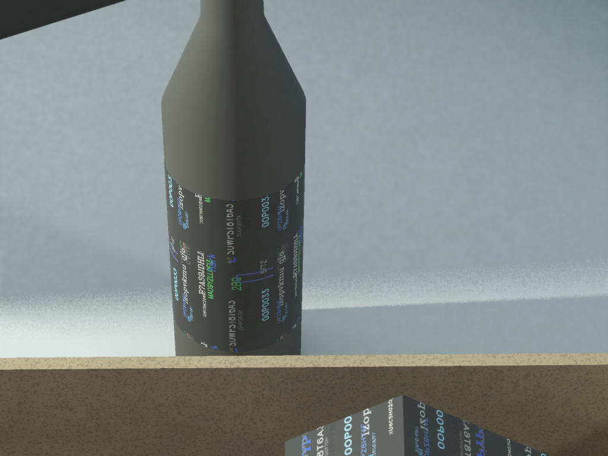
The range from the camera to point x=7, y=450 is 63.7 centimetres.
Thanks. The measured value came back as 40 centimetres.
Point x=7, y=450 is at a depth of 40 centimetres.
